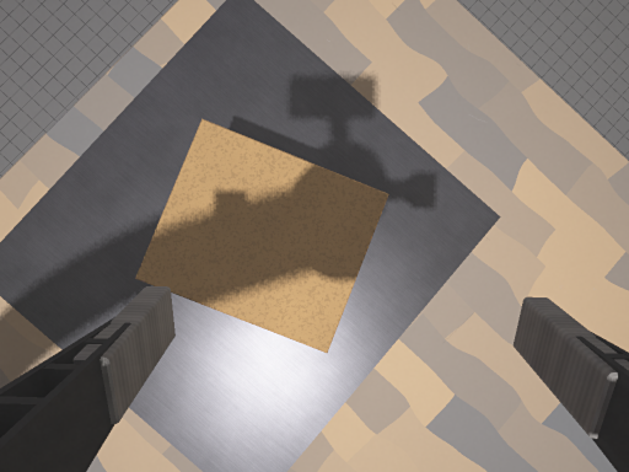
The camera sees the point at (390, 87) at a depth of 33 centimetres.
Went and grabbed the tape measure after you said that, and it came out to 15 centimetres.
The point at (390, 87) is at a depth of 15 centimetres.
